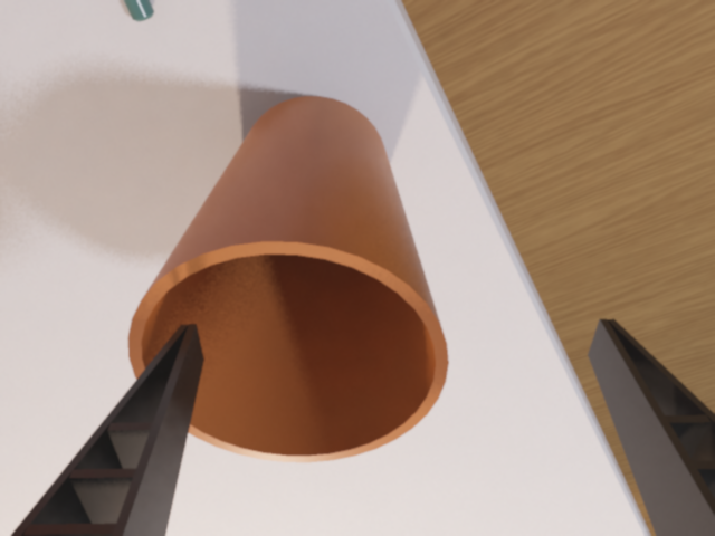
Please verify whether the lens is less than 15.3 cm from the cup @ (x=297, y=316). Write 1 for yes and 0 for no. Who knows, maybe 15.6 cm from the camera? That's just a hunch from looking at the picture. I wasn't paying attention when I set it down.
0

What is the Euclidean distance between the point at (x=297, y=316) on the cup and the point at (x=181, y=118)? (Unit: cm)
It's about 8 cm.

